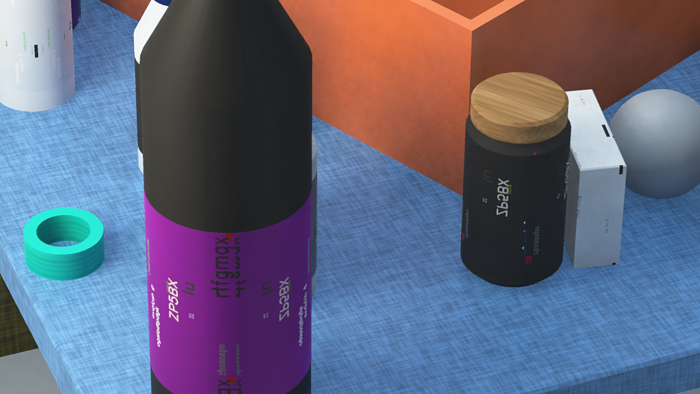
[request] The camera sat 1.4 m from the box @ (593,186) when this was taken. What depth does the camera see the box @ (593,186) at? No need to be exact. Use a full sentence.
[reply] The box @ (593,186) is at a depth of 1.4 m.
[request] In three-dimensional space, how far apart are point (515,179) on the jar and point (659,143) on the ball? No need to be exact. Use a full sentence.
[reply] Measured point to point, point (515,179) on the jar and point (659,143) on the ball are 0.1 m apart.
